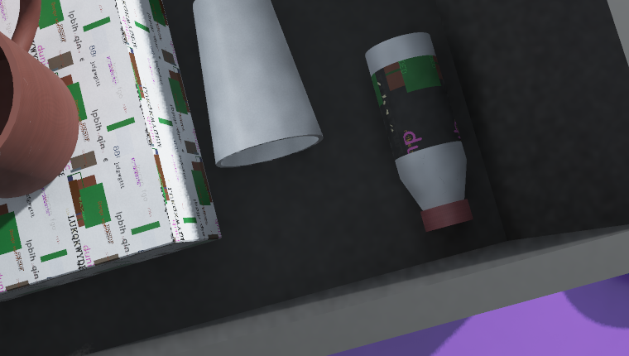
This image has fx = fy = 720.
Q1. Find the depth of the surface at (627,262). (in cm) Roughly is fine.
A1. ~25 cm.

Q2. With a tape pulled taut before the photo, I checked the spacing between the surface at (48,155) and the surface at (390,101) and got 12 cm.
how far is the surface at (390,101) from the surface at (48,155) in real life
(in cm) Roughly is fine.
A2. 12 cm.

